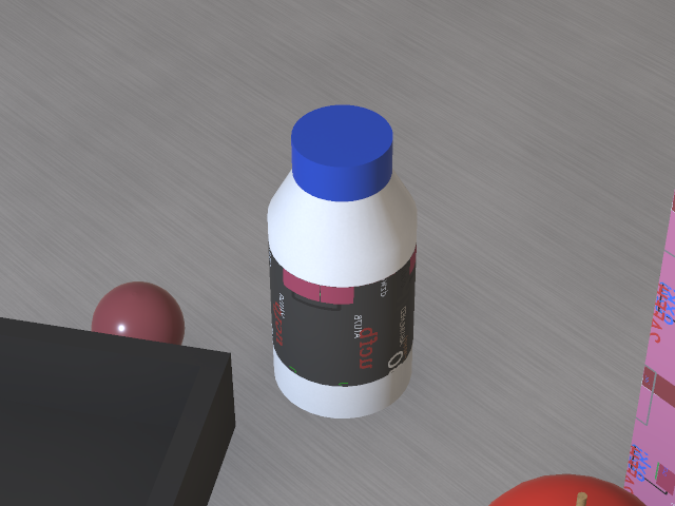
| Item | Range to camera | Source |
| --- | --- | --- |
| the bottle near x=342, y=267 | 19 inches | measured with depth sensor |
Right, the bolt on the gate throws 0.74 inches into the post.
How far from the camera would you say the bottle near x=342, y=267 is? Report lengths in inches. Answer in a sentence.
The depth is 19 inches.

